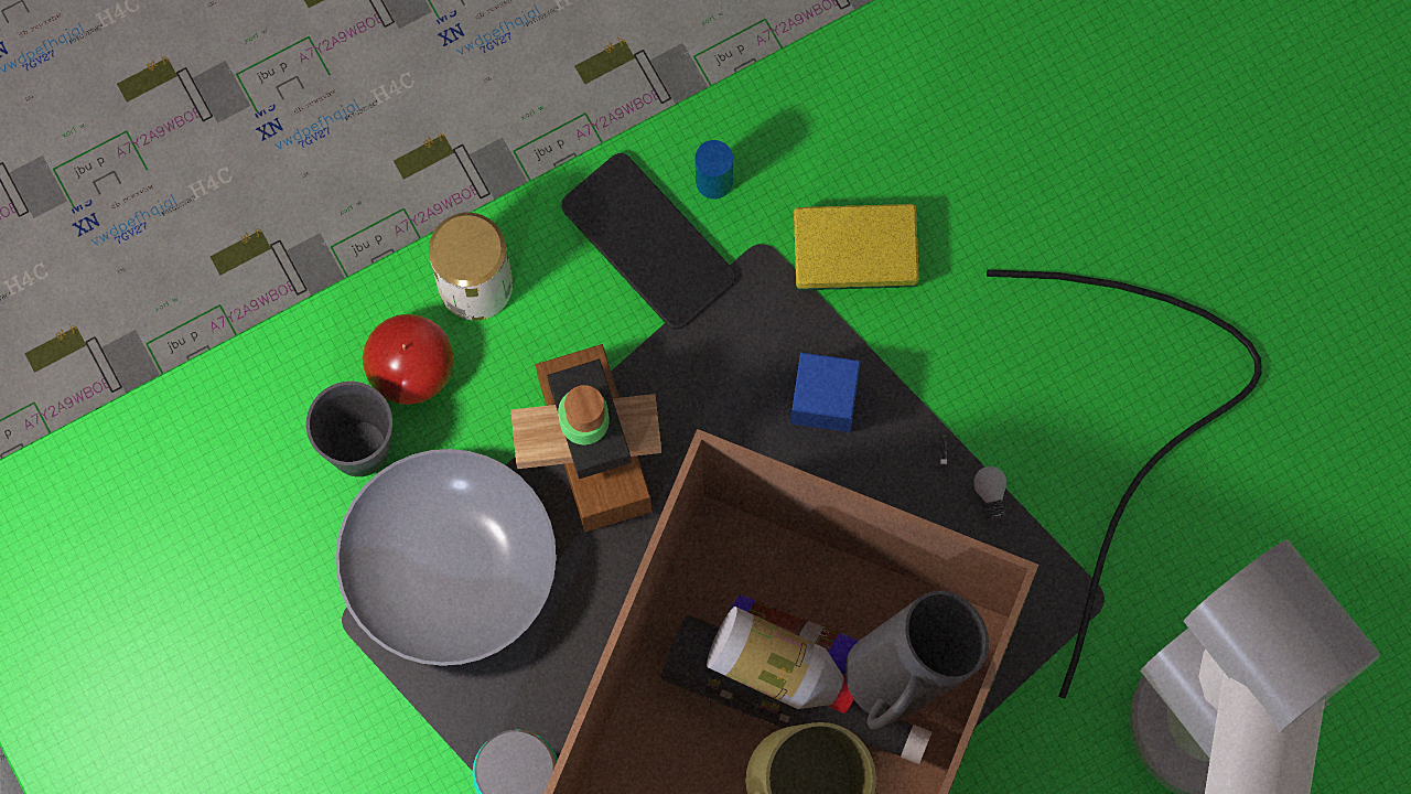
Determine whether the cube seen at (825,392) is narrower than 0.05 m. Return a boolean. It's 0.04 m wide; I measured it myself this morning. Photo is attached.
true
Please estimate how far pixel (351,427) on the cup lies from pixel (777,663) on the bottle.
0.36 m
